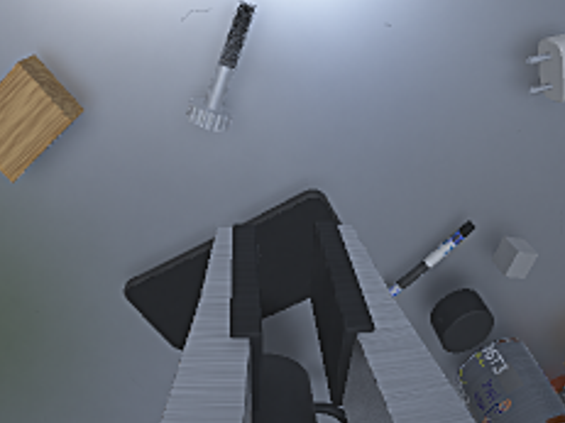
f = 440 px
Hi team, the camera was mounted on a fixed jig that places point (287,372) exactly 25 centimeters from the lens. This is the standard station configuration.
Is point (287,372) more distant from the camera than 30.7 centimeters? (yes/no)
no
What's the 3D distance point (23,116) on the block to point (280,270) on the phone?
13.9 centimeters
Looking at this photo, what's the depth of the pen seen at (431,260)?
22.9 centimeters
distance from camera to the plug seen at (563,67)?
16.8 centimeters
